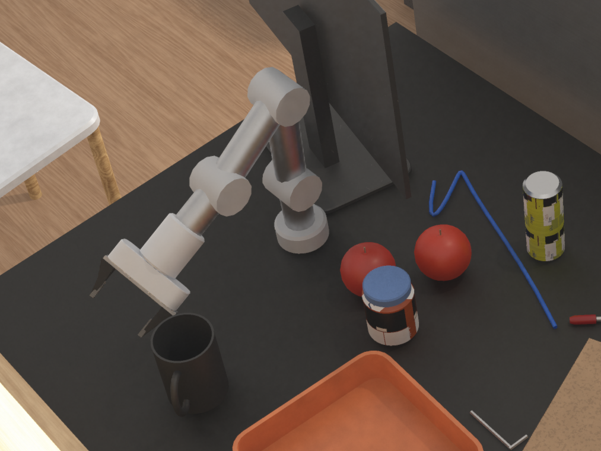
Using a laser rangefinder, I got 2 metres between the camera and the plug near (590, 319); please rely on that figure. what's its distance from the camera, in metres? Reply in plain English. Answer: Measured from the camera, the plug near (590, 319) is 2 metres away.
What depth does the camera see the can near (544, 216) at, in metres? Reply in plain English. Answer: In camera coordinates, the can near (544, 216) has a depth of 2.02 metres.
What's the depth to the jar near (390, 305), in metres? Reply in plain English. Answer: The range from the camera to the jar near (390, 305) is 1.97 metres.
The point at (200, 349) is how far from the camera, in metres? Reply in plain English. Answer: The range from the camera to the point at (200, 349) is 2.03 metres.
